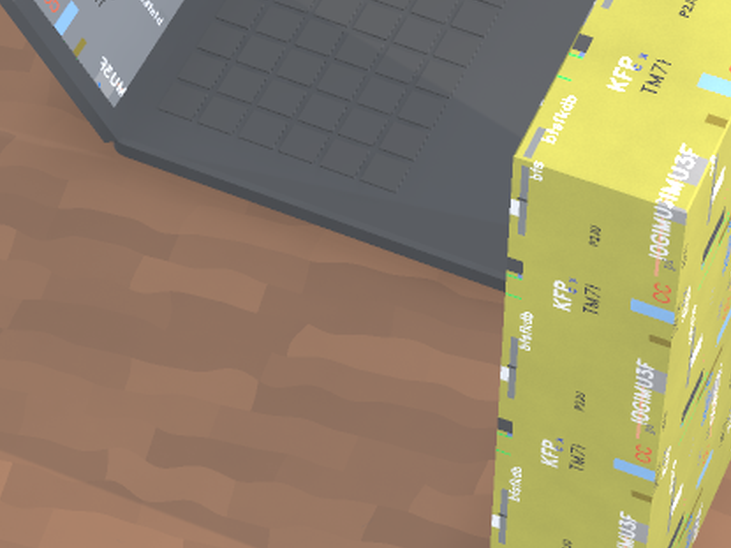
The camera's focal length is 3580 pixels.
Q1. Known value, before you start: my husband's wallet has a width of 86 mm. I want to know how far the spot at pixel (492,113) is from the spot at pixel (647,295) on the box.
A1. ~359 mm.

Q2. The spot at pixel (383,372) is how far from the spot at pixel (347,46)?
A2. ~166 mm.

